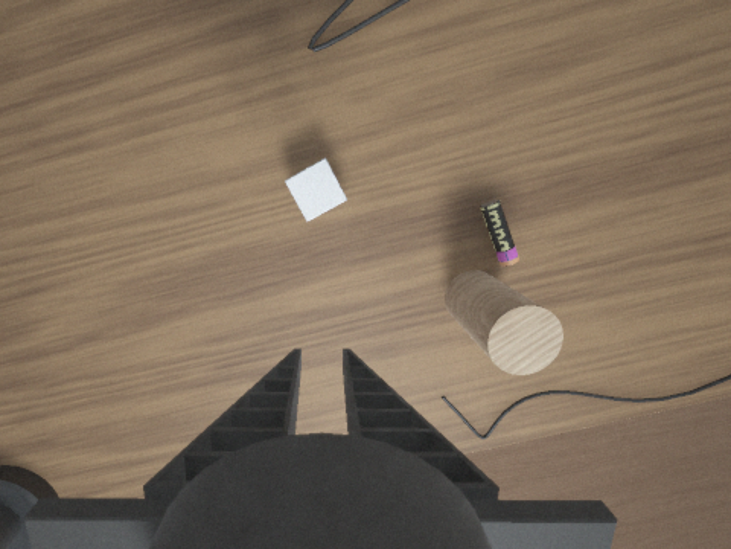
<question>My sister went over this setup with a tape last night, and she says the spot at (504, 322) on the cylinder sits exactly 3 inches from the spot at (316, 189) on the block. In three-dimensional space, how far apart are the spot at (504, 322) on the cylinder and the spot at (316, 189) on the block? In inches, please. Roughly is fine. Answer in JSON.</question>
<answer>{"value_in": 3}</answer>
